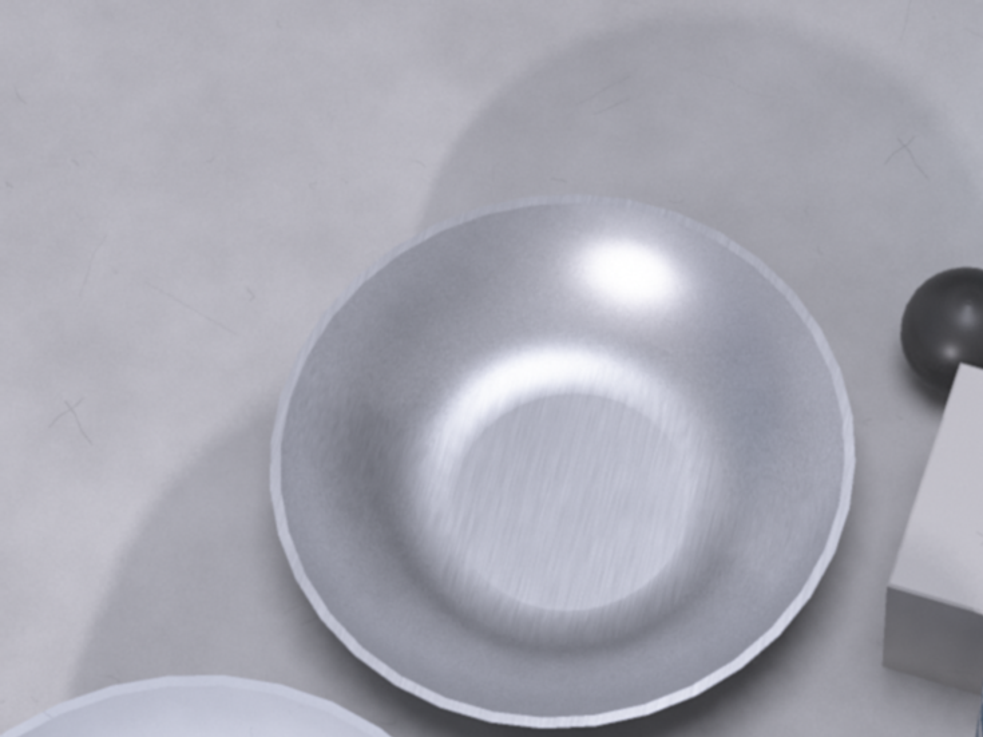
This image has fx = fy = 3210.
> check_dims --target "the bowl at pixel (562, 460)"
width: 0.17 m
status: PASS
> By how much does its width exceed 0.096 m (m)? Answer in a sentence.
Going by the figure you gave, it's 0.074 m.
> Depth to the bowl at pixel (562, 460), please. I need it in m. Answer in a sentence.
That's 0.974 m.
